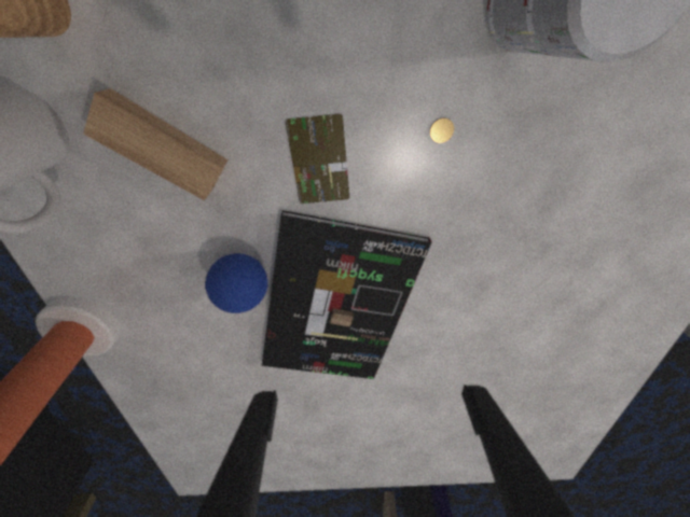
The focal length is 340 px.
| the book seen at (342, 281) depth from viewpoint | 0.406 m |
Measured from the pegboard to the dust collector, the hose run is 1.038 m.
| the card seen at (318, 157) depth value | 0.333 m |
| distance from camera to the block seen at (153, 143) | 0.299 m |
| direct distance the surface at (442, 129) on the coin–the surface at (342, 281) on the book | 0.198 m |
